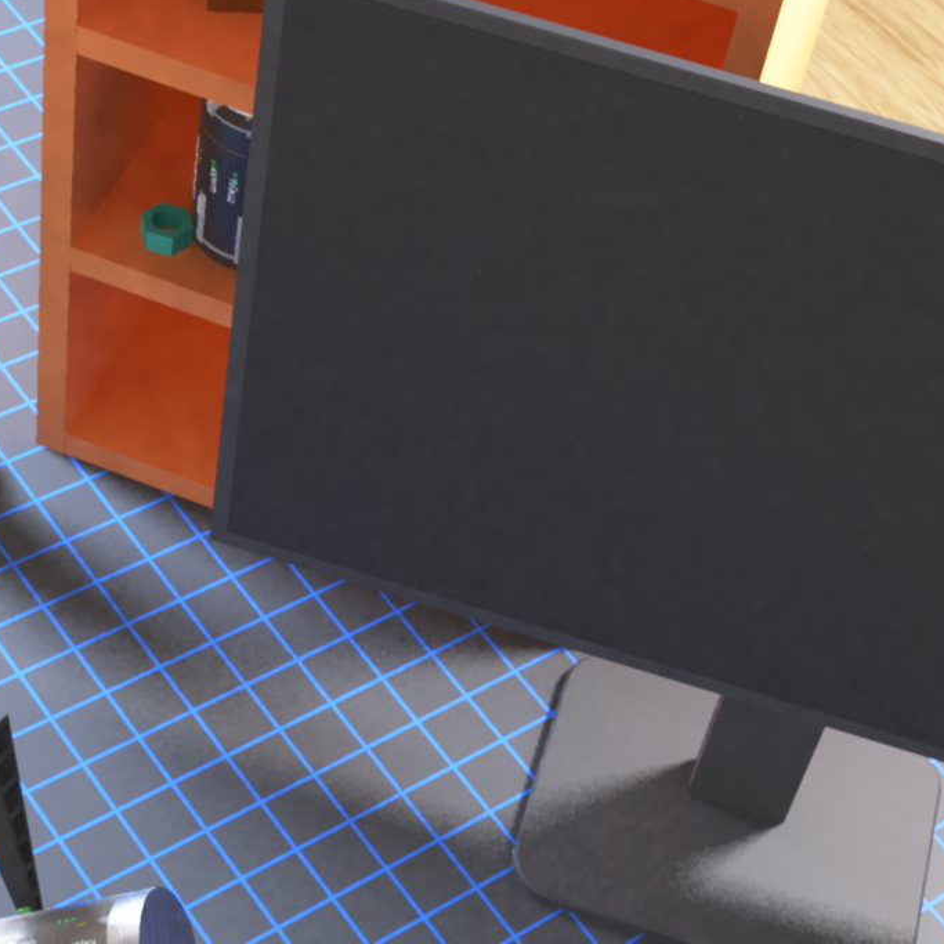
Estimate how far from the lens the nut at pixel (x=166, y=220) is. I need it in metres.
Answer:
The nut at pixel (x=166, y=220) sits about 1.358 m away.
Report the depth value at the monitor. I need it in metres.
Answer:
Around 1.147 m.
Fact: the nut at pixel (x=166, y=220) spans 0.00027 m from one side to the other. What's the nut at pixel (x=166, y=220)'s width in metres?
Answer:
About 0.028 m, going by the photo. Is 0.00027 m a typo?
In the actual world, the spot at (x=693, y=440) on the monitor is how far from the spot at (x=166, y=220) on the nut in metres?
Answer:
Roughly 0.364 m.
